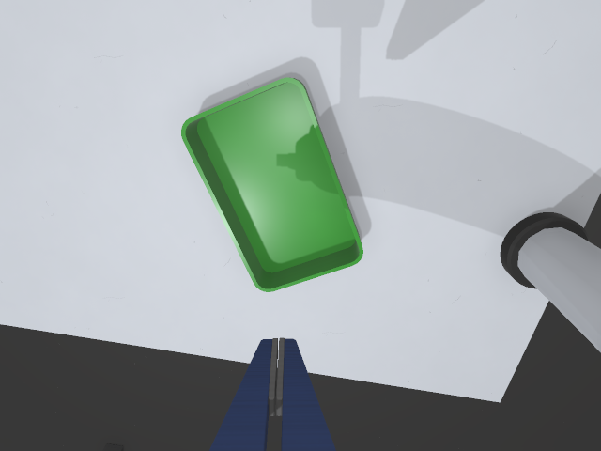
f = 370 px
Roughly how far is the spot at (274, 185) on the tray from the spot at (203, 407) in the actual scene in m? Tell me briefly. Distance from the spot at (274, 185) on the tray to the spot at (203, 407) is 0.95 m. It's 0.95 m.
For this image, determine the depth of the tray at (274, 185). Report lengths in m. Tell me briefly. Depth: 0.31 m.
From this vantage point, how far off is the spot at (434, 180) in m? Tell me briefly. 0.31 m.
